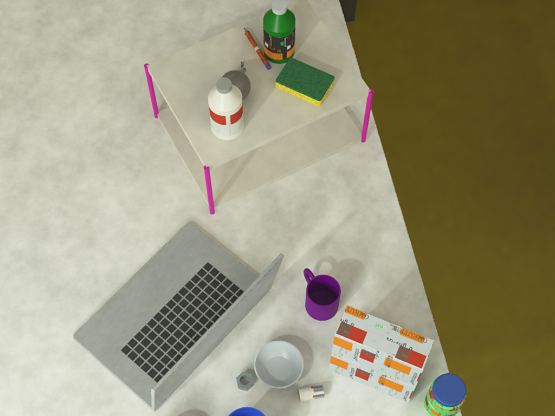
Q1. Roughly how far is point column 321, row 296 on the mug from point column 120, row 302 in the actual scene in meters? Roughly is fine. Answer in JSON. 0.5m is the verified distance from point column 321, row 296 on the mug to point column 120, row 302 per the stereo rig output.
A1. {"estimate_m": 0.5}

